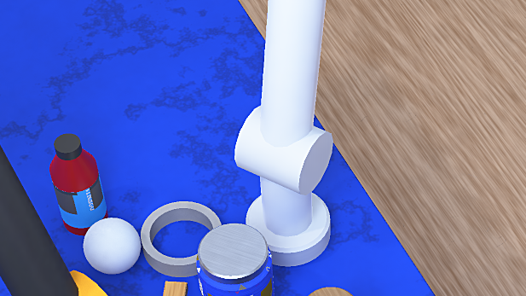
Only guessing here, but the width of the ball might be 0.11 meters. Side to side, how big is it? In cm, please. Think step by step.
Distance from the camera ≈ 158.8 cm
Opposite edges: (83, 246), (140, 246)
Size in pixels = 140 - 83 = 57 px
Focal length ≈ 1360 px
Physical size = distance from the camera * size in pixels / focal length = 158.8 * 57 / 1360 = 6.7 cm
